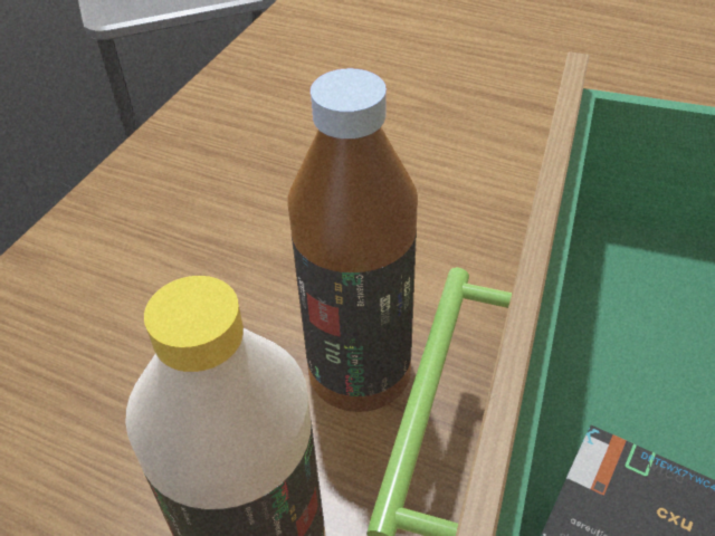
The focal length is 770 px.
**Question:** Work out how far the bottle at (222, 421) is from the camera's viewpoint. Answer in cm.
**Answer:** 25.5

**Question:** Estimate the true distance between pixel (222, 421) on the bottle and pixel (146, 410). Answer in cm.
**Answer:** 2.9

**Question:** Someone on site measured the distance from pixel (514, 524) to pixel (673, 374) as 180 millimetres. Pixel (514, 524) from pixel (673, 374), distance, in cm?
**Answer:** 18

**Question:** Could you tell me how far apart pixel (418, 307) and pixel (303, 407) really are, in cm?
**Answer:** 18.9

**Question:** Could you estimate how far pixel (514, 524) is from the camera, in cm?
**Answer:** 24.8

